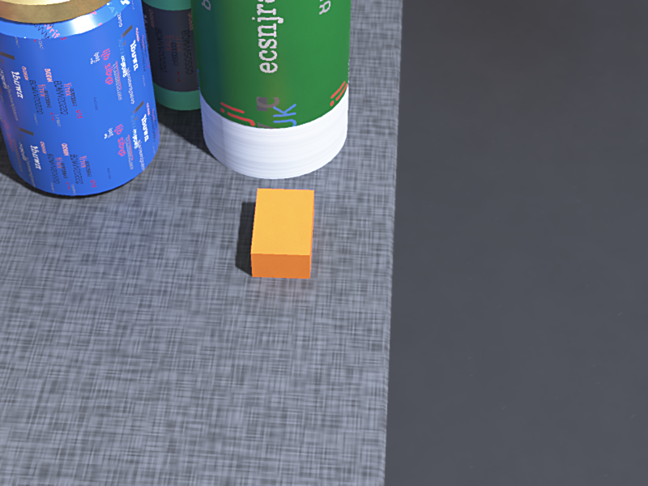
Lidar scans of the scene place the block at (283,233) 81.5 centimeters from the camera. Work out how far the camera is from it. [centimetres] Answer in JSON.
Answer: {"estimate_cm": 81.5}
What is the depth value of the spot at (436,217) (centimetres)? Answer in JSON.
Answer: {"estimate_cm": 206.6}
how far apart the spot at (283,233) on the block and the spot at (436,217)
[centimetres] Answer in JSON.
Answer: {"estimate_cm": 127.3}
